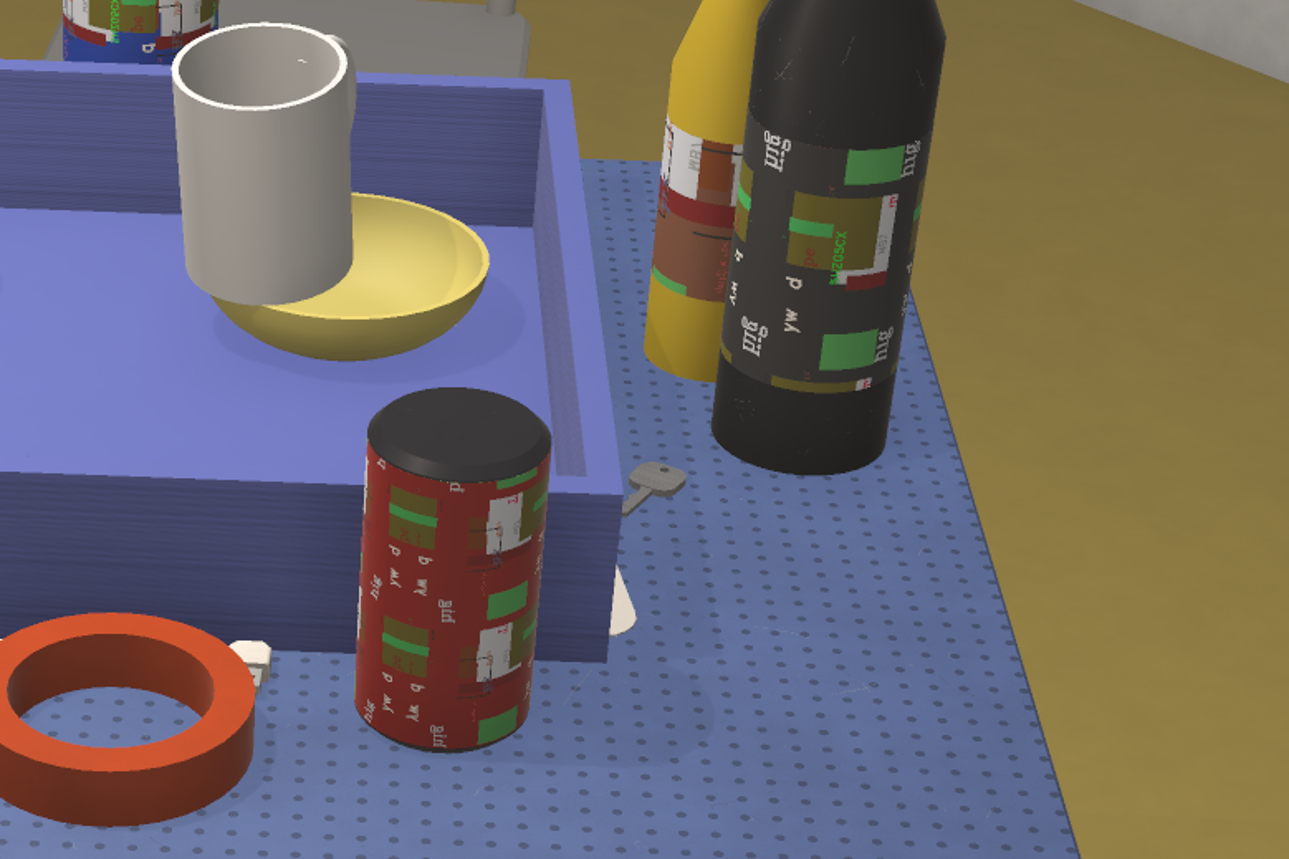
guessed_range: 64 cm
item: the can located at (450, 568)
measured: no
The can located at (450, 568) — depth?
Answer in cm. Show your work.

Real size ≈ 6.4 cm
Edges: (361, 562), (539, 577)
Apparent size = √((539 - 361)² + (577 - 562)²) = 179 px
Focal length ≈ 3200 px
Distance from the camera = focal length · real size / apparent size = 3200 · 6.4 / 179 = 114.4 cm
